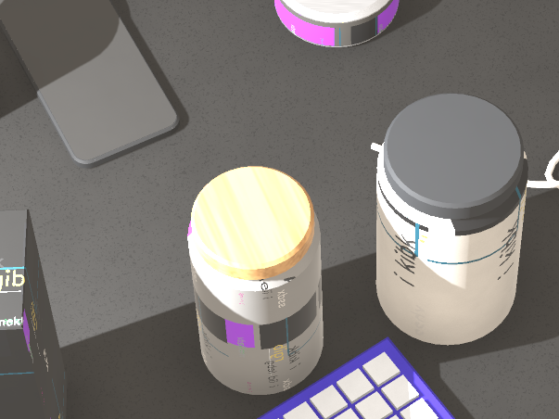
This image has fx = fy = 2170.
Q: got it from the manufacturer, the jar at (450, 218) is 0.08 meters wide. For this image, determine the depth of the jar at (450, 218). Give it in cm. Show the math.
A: Physical span ≈ 8.0 cm, as given
Opposite edges: (376, 216), (522, 221)
Span in pixels = √((522 − 376)² + (221 − 216)²) = 146 px
Depth = focal length × physical span ÷ span in pixels = 2170 × 8.0 ÷ 146 = 118.9 cm
